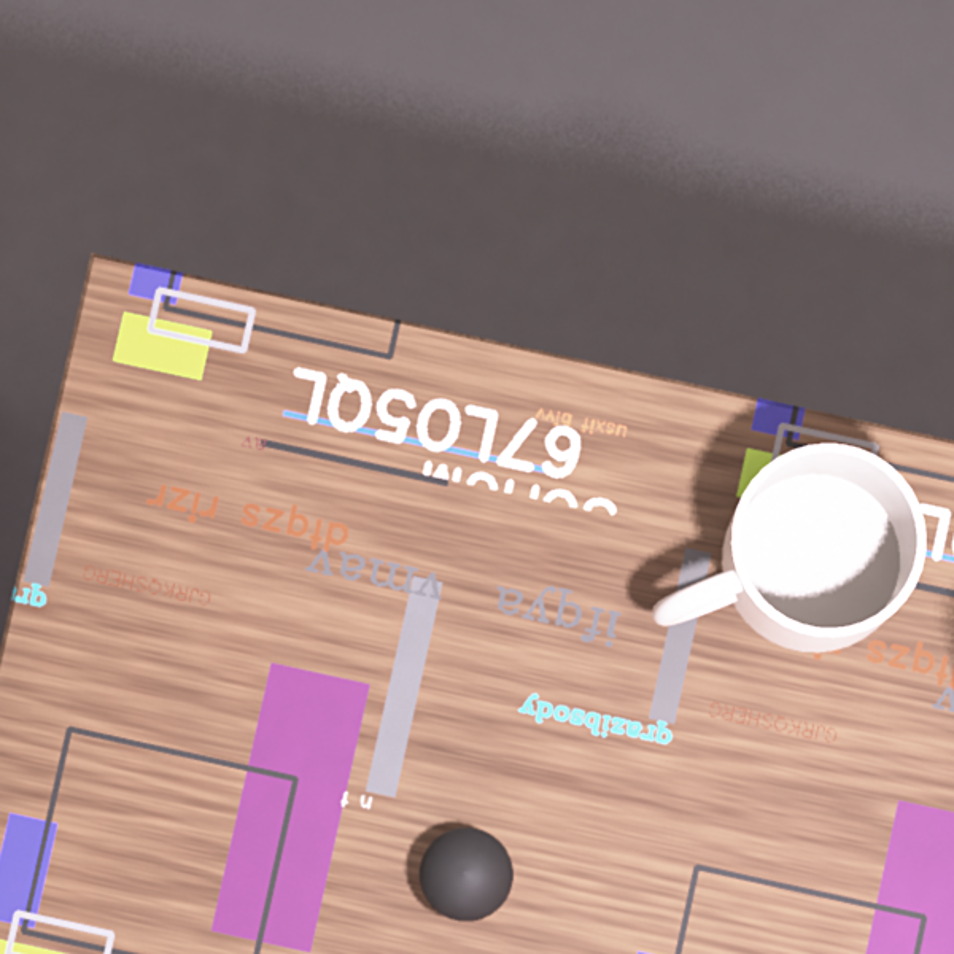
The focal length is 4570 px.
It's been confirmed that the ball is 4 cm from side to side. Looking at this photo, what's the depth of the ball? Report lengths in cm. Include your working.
Physical span = 4.0 cm (as stated)
Endpoints: (420, 874), (512, 874)
Apparent span = 512 - 420 = 92 px
Depth = focal length * physical span / apparent span = 4570 * 4.0 / 92 = 198.7 cm
